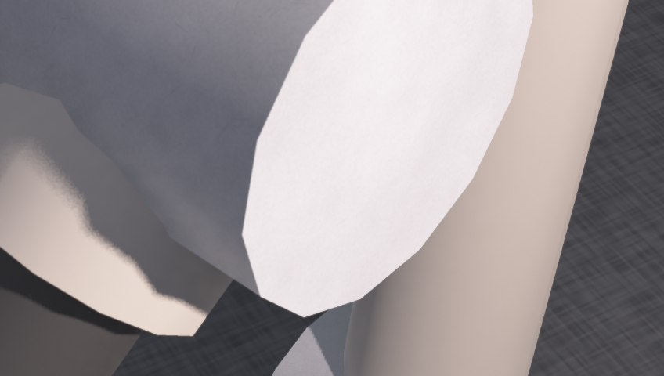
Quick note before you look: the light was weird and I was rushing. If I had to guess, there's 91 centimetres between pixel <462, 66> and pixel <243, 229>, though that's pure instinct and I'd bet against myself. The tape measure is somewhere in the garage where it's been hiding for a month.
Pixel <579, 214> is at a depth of 106.7 centimetres.
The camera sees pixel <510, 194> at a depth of 63 centimetres.
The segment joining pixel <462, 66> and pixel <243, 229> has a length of 7.8 centimetres.
